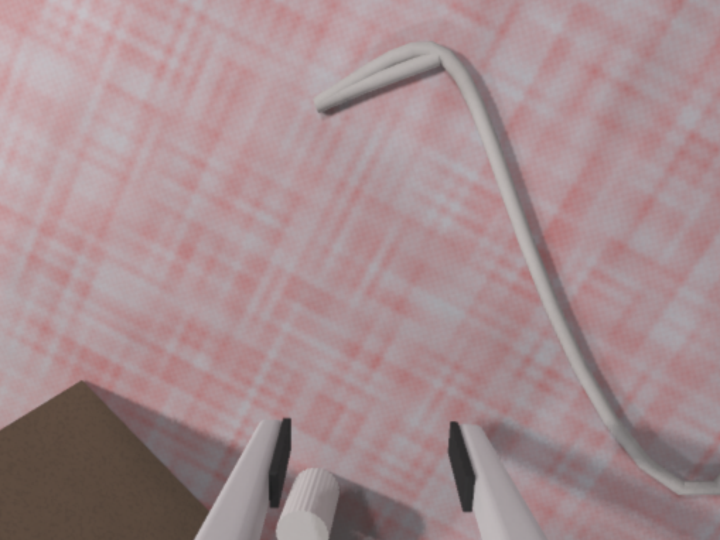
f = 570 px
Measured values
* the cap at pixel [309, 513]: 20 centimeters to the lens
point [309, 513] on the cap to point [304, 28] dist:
17.1 centimeters
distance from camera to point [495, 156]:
19.9 centimeters
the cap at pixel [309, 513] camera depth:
20 centimeters
